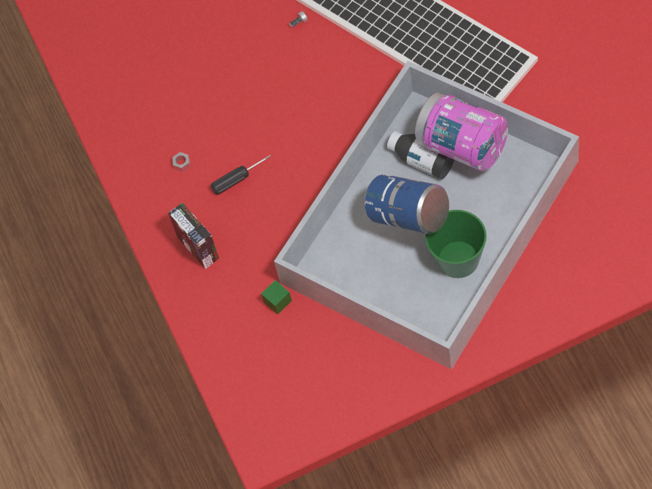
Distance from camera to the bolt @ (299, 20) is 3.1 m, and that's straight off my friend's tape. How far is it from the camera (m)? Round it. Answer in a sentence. In camera coordinates, the bolt @ (299, 20) has a depth of 3.1 m.
